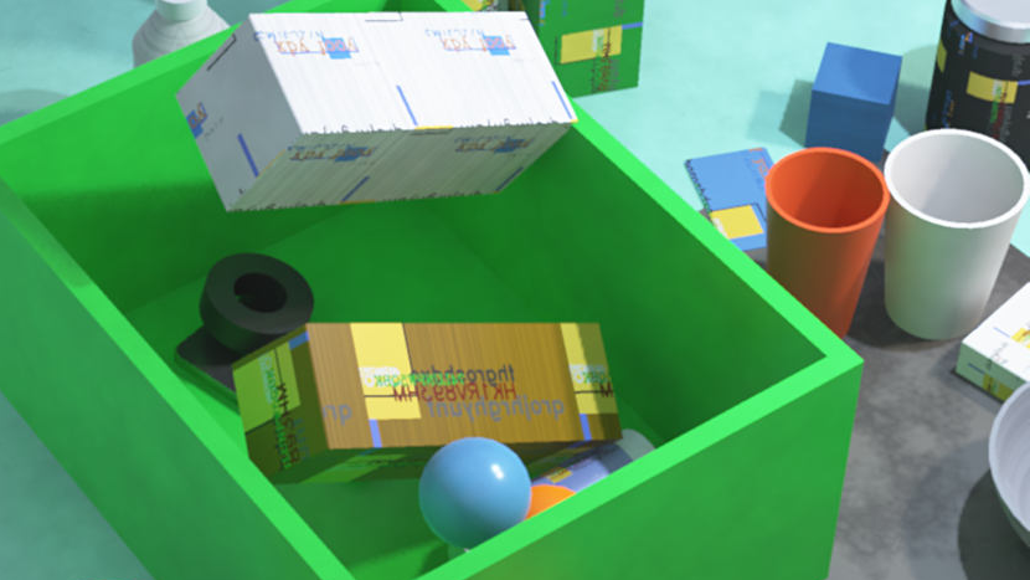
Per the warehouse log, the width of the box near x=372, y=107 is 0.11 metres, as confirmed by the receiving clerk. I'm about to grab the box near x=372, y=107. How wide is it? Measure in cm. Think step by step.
Real span = 11.0 cm (your figure)
There's nothing to calculate: the width is 11.0 cm.
